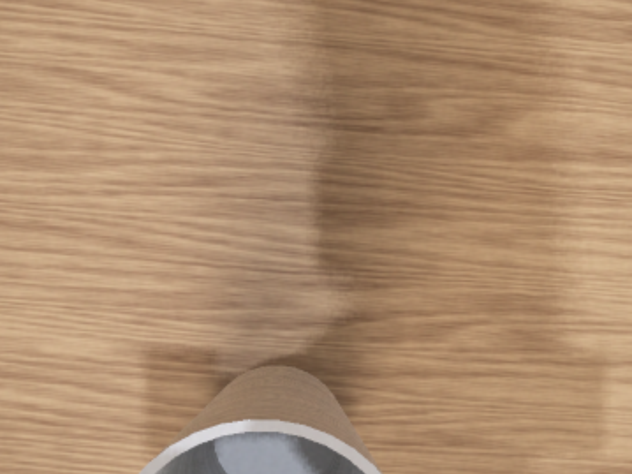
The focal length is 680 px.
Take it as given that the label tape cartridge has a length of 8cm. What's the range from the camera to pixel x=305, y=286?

Pixel x=305, y=286 sits 28.2cm from the camera.

